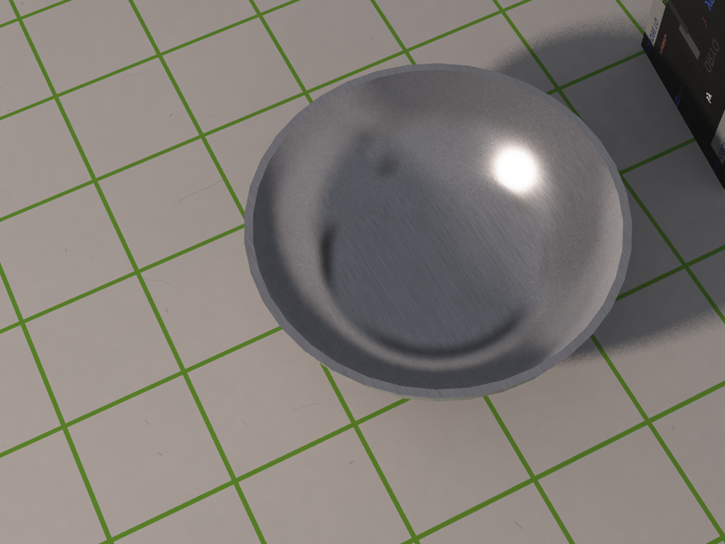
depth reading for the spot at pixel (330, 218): 45 centimeters
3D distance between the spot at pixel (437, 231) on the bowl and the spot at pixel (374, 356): 5.9 centimeters
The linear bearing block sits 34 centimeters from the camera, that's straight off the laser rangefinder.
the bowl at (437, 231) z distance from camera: 45.4 centimeters
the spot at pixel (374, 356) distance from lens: 42.4 centimeters
